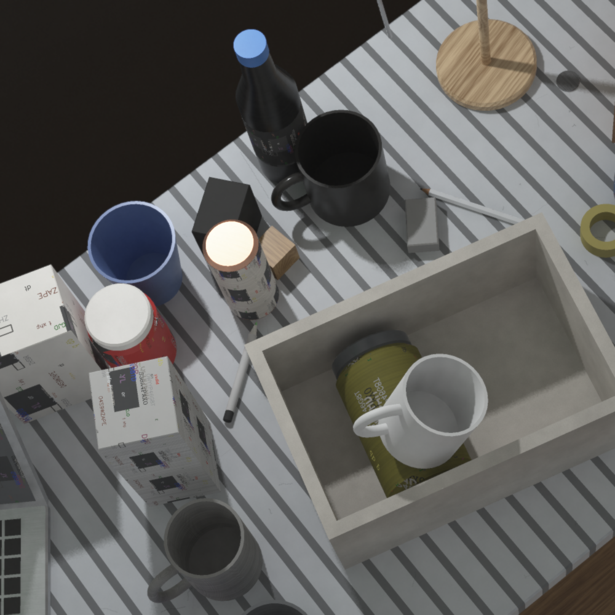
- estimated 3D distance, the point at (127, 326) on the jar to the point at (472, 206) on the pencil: 0.37 m
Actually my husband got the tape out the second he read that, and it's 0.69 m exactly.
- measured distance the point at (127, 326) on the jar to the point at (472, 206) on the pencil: 0.69 m
